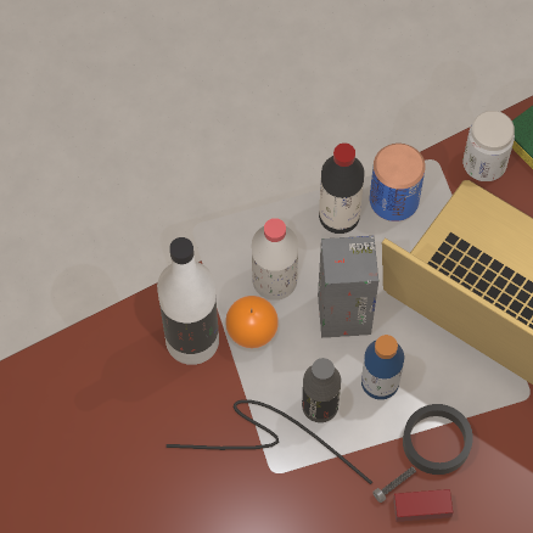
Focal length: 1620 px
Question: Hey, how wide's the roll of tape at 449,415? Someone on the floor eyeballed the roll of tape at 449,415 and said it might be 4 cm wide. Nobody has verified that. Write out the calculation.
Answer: Distance from the camera ≈ 221.8 cm
Endpoints: (403, 439), (472, 439)
Size in pixels = 472 − 403 = 69 px
True size = distance from the camera × size in pixels ÷ focal length = 221.8 × 69 ÷ 1620 = 9.4 cm
